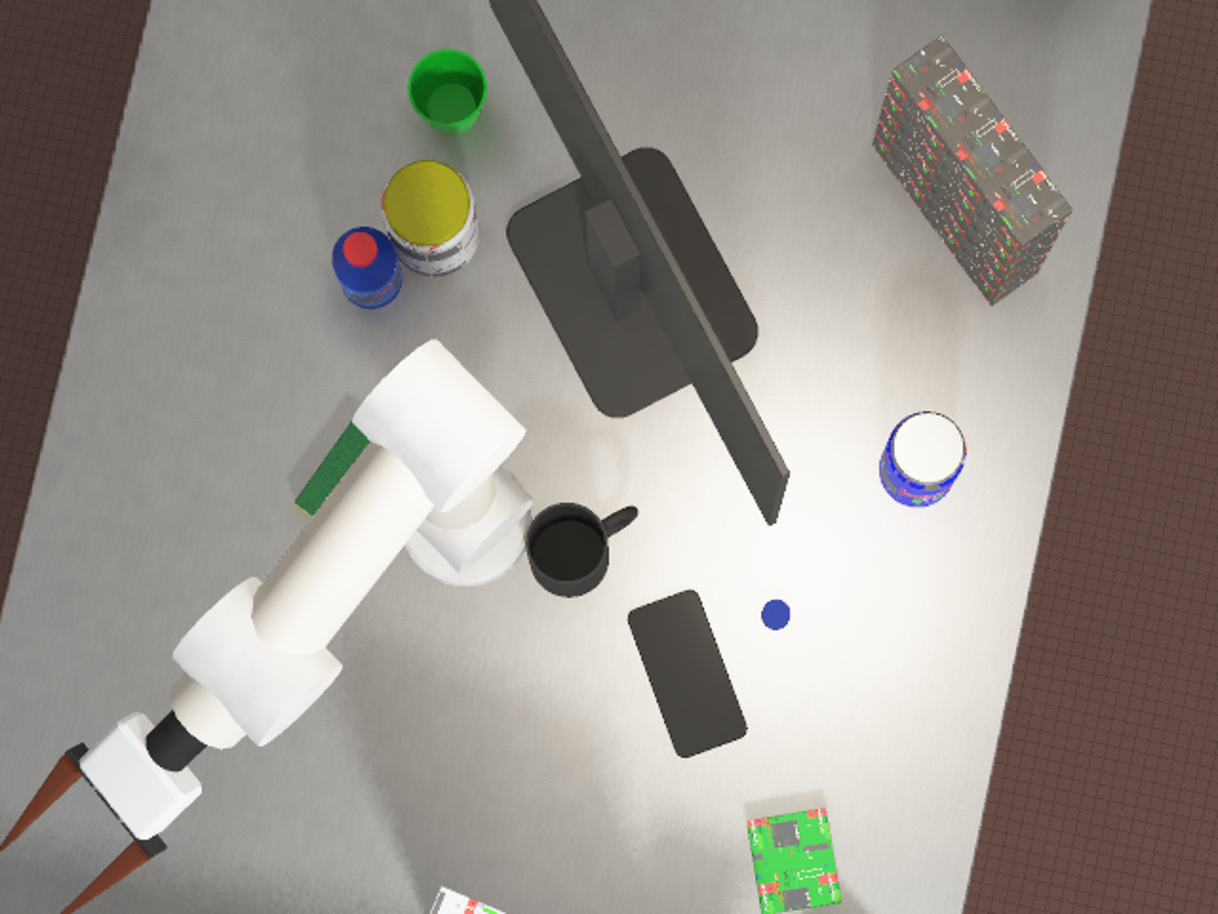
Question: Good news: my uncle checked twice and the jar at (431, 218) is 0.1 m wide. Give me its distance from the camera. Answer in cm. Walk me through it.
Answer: Real size: about 10.0 cm (as stated)
Endpoints: (389, 231), (472, 204)
Size in pixels = sqrt((472 - 389)^2 + (231 - 204)^2) = 87 px
Focal length: about 3850 px
Depth = focal length * real size / size in pixels = 3850 * 10.0 / 87 = 442.5 cm
